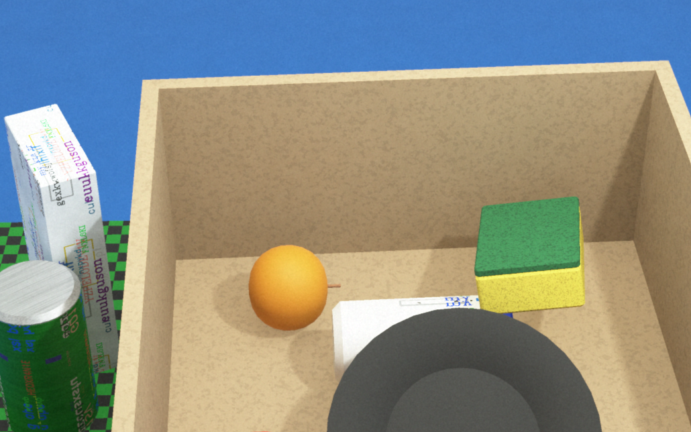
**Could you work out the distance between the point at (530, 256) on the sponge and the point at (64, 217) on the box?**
About 327 millimeters.

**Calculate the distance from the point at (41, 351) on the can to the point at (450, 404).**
About 279 millimeters.

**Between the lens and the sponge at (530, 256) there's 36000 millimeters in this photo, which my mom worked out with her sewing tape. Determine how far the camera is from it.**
Roughly 1113 millimeters. The 36000 millimeters figure must have the wrong number or unit.

